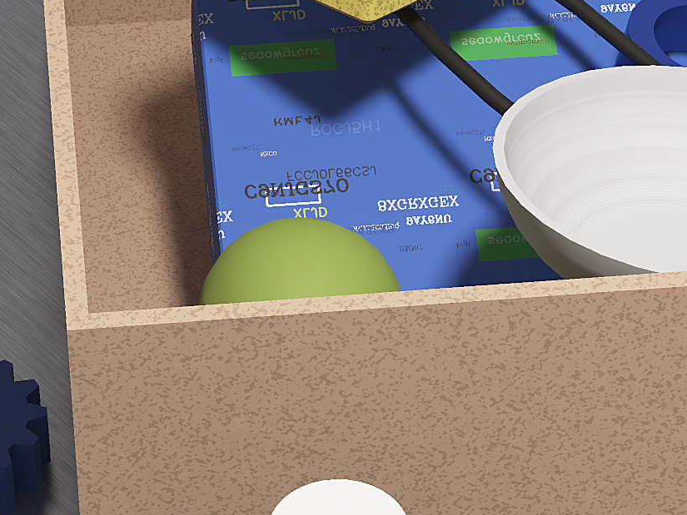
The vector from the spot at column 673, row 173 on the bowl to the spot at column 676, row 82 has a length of 2.6 cm.
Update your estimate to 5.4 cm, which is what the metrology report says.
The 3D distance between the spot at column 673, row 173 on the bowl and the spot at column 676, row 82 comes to 5.4 cm.
